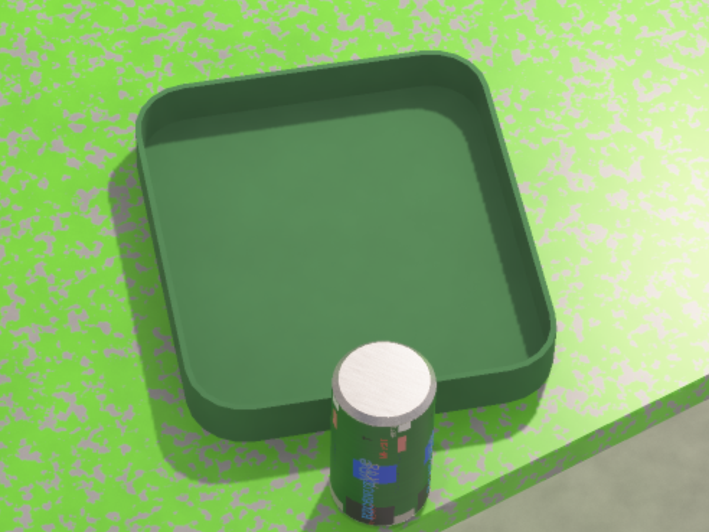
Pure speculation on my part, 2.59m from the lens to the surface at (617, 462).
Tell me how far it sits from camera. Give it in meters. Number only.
3.1
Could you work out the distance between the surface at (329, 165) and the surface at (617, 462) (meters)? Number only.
0.72
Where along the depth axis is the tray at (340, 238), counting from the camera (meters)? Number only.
2.42
